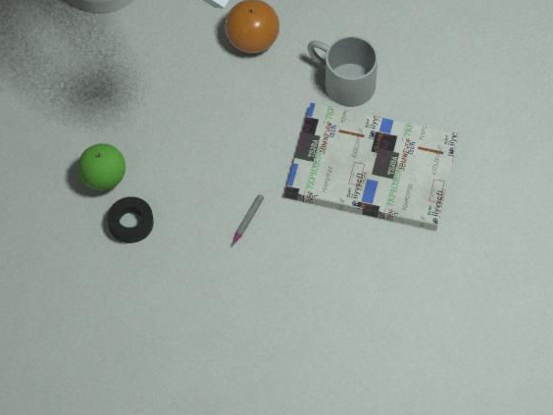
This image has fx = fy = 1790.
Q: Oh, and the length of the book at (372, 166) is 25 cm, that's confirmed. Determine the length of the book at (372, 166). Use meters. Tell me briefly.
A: The overall length of the book at (372, 166) works out to 0.25 meters.
